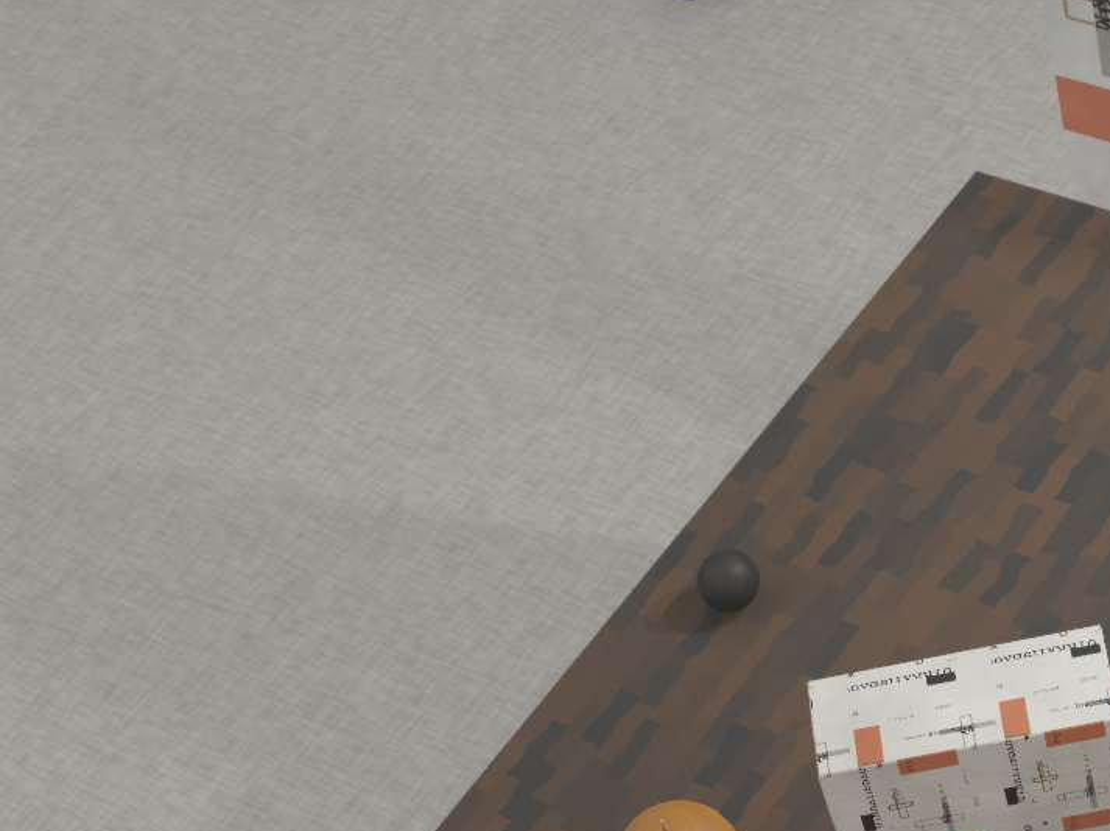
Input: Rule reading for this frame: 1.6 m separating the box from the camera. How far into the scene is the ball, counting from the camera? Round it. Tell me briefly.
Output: The ball has a depth from the camera of 1.9 m.
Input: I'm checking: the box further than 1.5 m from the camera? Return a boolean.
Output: True
